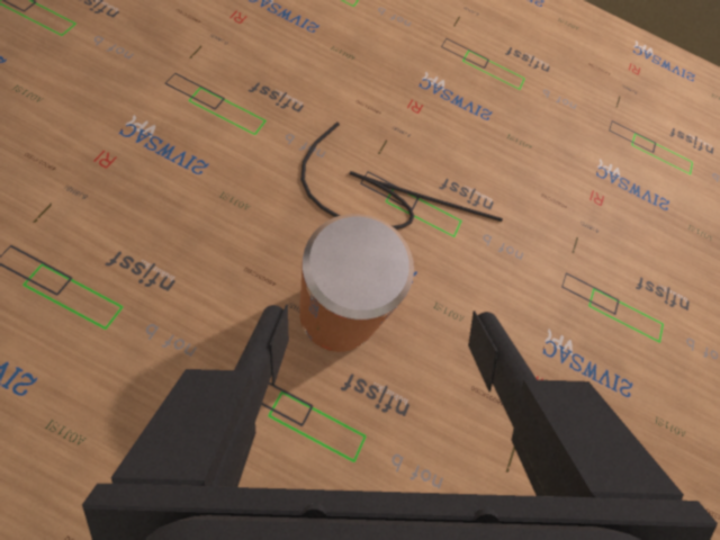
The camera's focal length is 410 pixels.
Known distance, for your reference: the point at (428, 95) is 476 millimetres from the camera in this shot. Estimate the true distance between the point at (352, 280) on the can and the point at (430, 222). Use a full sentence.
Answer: Measured in 3D, the distance from the point at (352, 280) on the can to the point at (430, 222) is 196 millimetres.
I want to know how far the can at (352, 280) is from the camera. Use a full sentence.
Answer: The distance from the camera to the can at (352, 280) is 245 millimetres.
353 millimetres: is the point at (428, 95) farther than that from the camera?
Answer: Yes
